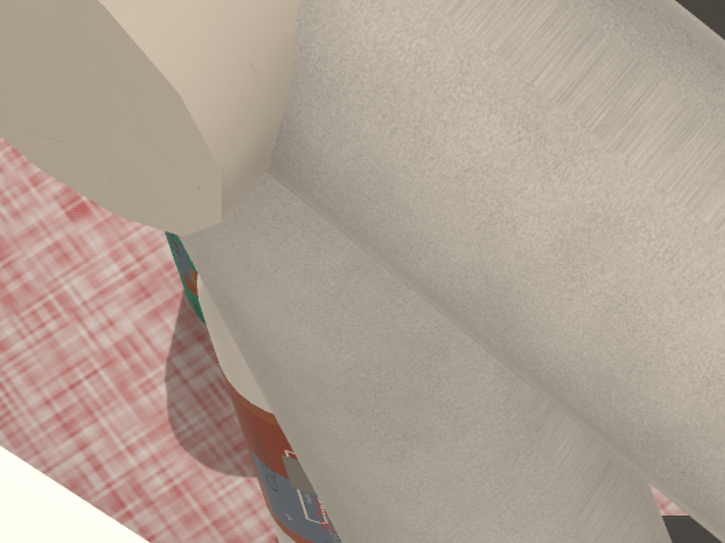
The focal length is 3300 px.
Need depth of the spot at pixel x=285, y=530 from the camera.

125.6 cm.

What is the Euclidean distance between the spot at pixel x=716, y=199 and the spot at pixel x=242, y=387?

50.7 cm.

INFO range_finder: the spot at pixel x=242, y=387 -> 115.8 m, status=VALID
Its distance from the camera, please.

It looks closer to 115.8 cm, so I'd double-check that 115.8 m.

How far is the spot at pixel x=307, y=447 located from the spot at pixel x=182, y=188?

15.4 cm.

